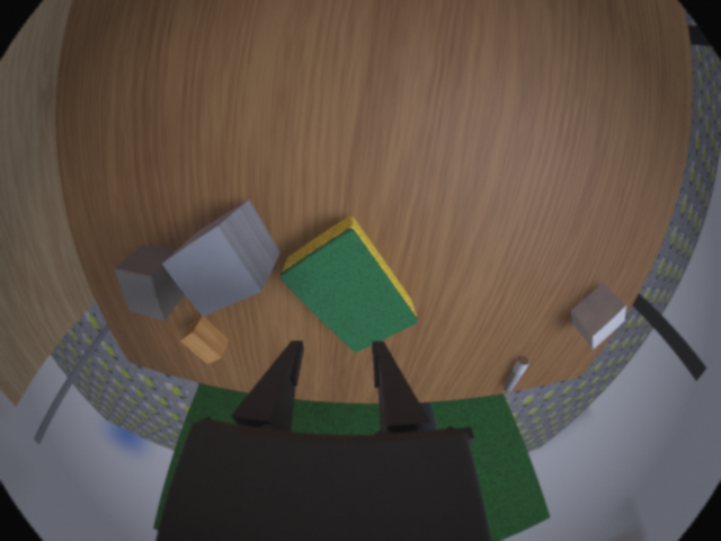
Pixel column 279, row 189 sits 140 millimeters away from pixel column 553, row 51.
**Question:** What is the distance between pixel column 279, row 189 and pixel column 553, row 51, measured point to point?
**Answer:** 140 millimeters

